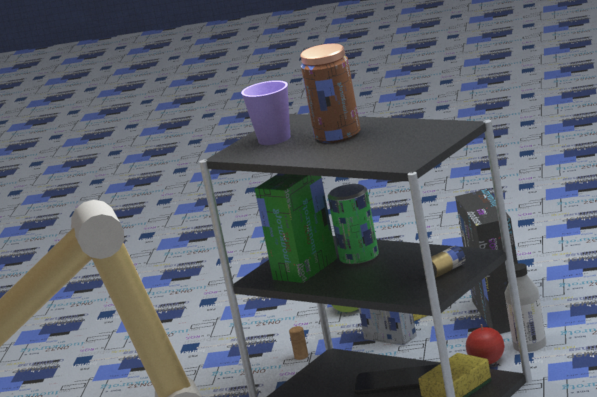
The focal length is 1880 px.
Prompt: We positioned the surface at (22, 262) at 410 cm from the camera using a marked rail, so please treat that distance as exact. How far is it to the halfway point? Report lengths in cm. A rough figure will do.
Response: 205 cm

